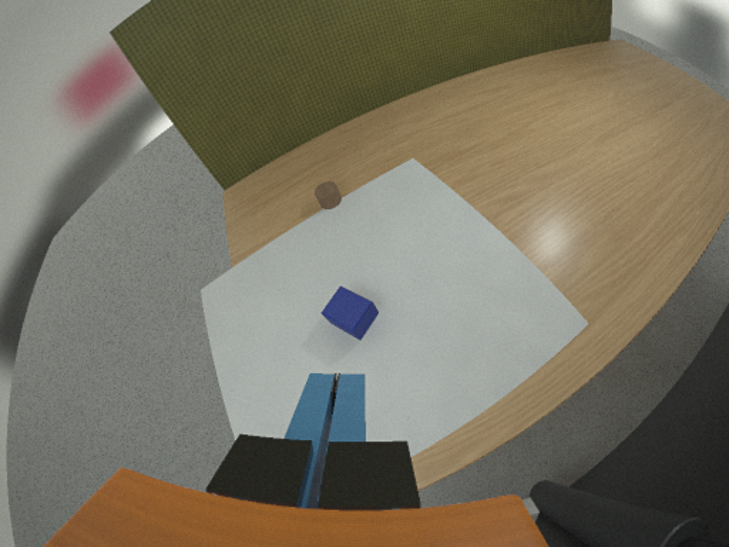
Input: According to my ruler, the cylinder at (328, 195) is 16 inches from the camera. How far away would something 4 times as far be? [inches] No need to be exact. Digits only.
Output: 64
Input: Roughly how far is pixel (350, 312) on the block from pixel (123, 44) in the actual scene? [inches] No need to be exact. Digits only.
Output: 22
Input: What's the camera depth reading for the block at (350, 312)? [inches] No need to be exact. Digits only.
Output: 12
